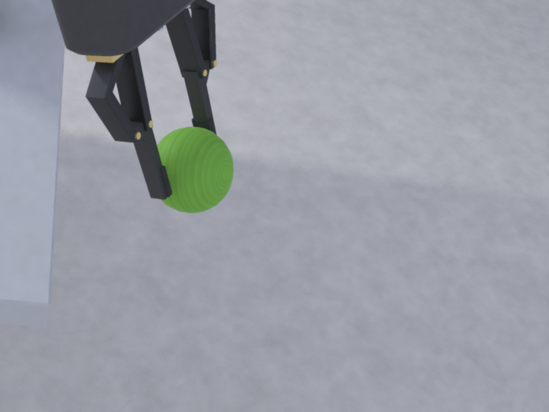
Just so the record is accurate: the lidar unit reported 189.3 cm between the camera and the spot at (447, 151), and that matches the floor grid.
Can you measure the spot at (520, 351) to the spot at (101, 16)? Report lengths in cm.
It comes to 122.3 cm.

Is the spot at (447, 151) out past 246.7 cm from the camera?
No

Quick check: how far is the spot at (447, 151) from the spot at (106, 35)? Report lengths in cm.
Straight line: 148.8 cm.

